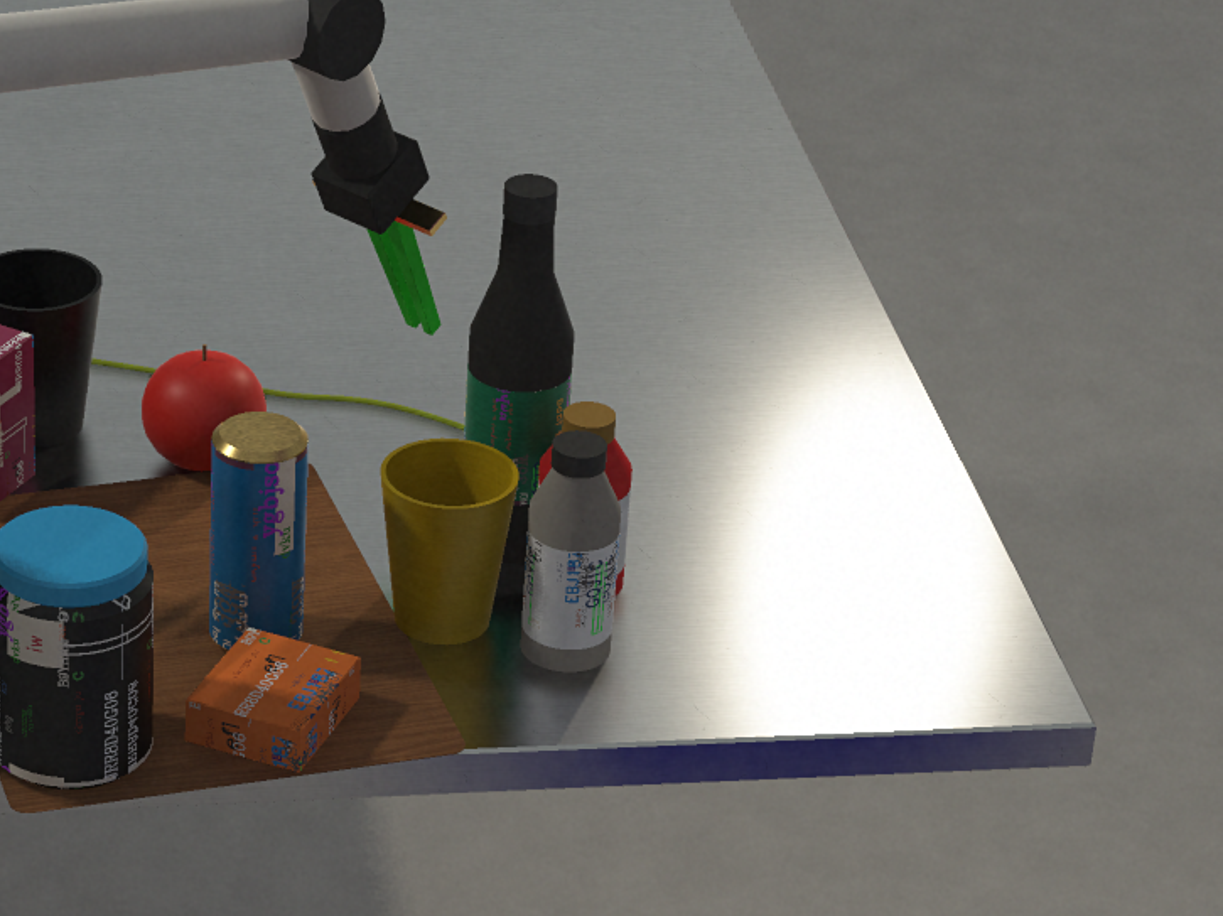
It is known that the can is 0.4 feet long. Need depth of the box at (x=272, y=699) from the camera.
Seen from the camera, the box at (x=272, y=699) lies at a depth of 6.9 feet.
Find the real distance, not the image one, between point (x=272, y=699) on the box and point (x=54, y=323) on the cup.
The vector from point (x=272, y=699) on the box to point (x=54, y=323) on the cup has a length of 1.1 feet.
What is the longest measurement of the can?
The span of the can along its longest direction is 0.4 feet.
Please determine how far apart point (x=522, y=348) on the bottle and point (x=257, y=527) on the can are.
The segment joining point (x=522, y=348) on the bottle and point (x=257, y=527) on the can has a length of 0.6 feet.
